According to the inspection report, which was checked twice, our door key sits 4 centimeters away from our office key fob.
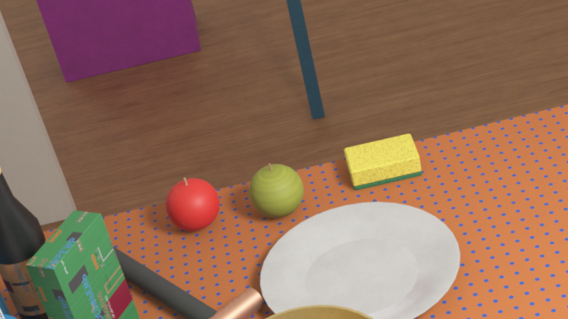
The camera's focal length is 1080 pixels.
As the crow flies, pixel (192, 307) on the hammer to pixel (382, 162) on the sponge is 31 centimeters.
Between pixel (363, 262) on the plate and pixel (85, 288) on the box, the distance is 32 centimeters.
